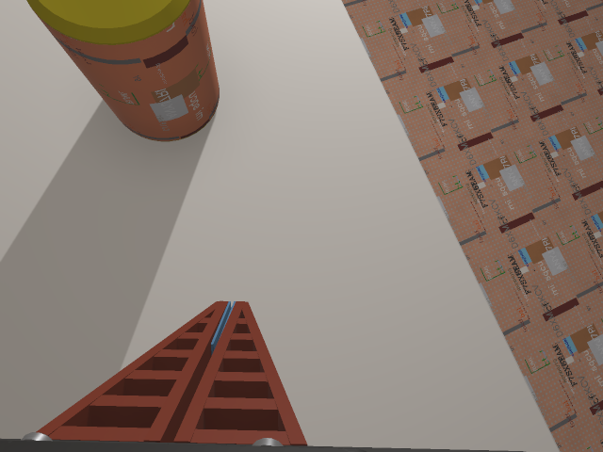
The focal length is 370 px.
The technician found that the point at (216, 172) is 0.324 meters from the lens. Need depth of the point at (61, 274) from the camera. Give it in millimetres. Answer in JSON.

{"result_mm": 295}

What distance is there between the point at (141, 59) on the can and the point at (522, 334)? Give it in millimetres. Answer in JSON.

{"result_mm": 1582}

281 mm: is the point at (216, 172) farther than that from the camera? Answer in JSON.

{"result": true}

